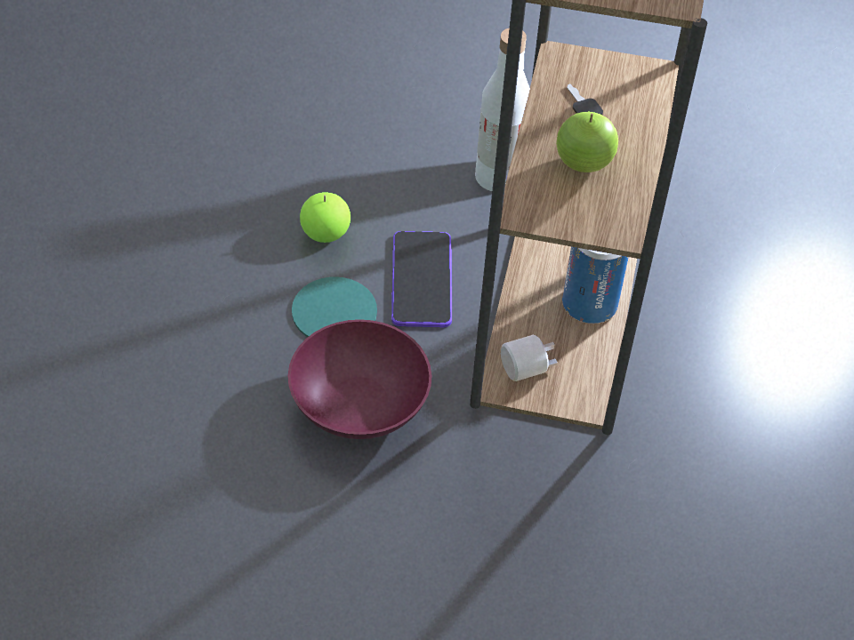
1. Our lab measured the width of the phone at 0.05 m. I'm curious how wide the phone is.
0.05 m
